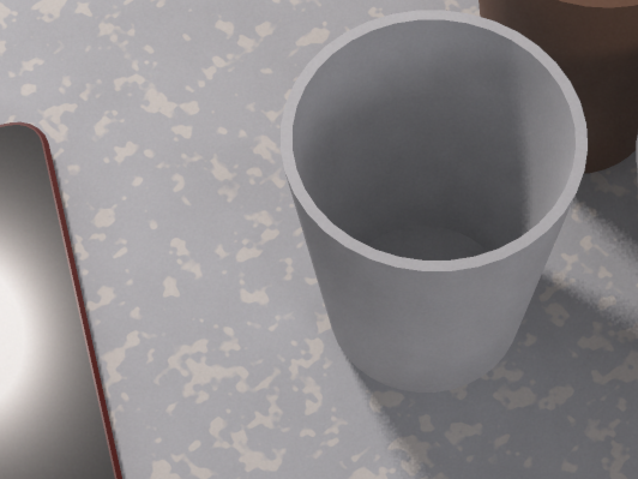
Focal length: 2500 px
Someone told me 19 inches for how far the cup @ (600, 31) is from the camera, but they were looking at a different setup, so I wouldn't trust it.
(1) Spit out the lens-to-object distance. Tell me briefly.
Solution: Roughly 25.4 inches.
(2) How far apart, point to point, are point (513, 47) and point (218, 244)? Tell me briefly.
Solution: Just about 4.7 inches.
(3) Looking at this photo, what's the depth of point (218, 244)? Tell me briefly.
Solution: Its depth is about 28.1 inches.
